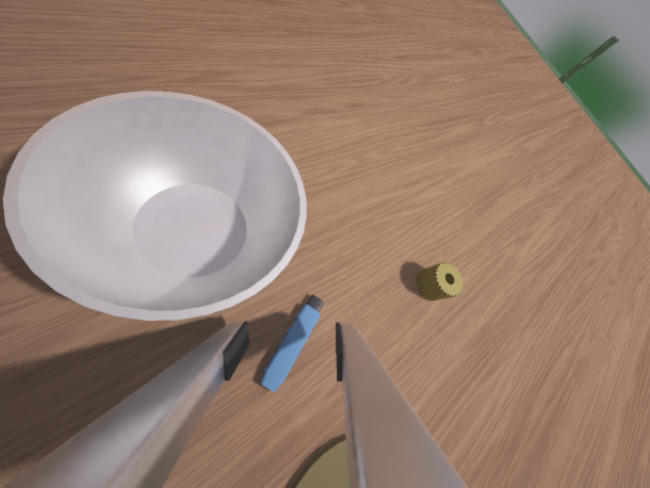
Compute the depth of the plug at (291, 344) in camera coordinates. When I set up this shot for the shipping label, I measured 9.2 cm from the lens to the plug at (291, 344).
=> The depth is 9.2 cm.
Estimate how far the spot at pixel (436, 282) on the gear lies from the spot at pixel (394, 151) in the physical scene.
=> It comes to 8.6 cm.
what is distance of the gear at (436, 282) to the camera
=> The depth is 11.5 cm.
